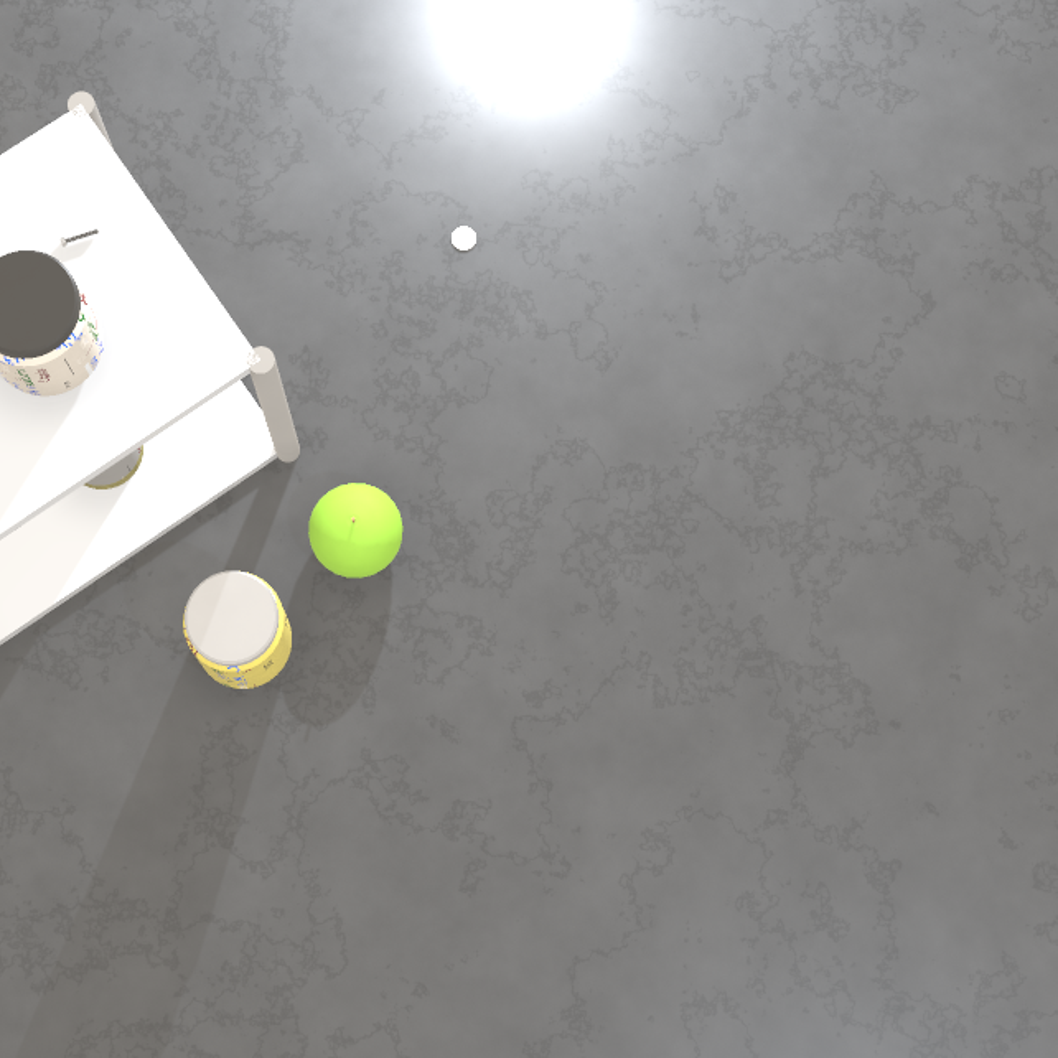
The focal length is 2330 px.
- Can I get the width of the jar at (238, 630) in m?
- 0.07 m.
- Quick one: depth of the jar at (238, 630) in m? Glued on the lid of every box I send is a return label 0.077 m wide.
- 1.76 m.
